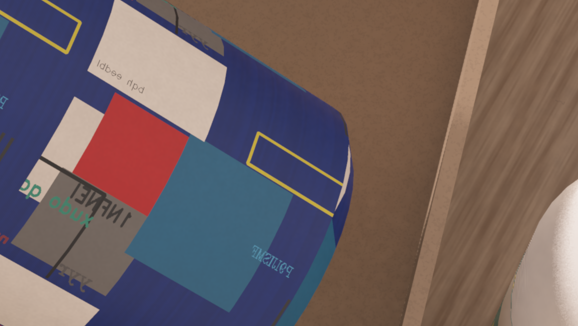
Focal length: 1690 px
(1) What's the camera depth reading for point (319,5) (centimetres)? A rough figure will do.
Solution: It's 54 centimeters away.
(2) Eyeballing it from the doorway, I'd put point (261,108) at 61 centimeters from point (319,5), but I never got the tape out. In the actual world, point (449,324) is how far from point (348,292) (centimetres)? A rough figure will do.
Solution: It comes to 3 centimeters.
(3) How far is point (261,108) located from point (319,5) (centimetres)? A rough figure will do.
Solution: About 18 centimeters.
